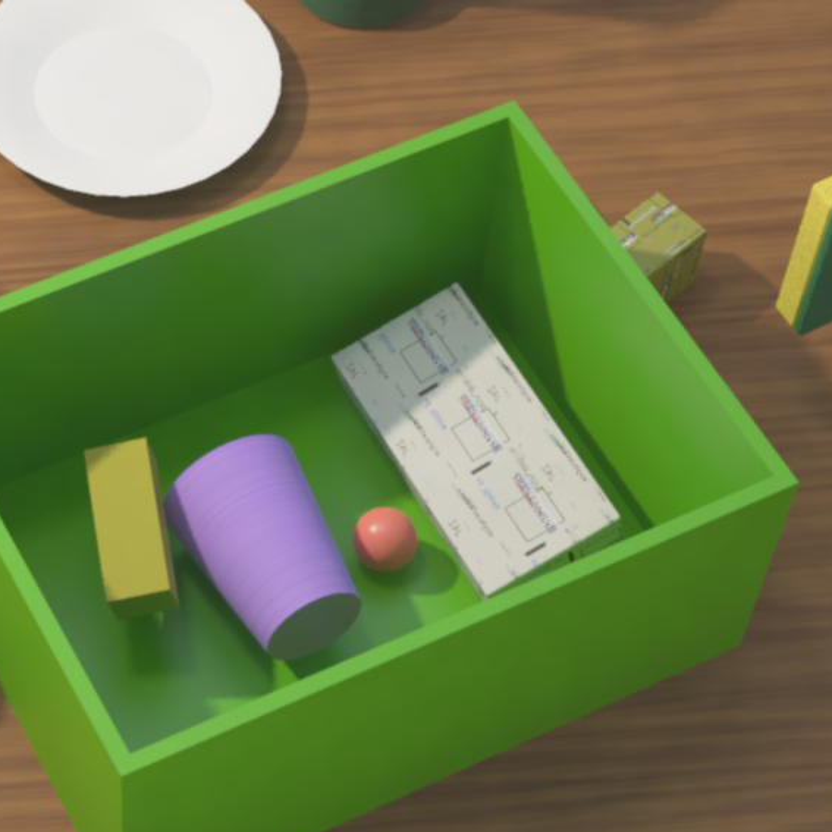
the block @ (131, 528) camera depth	153 cm
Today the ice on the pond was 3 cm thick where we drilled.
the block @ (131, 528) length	10 cm
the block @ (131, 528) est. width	4 cm
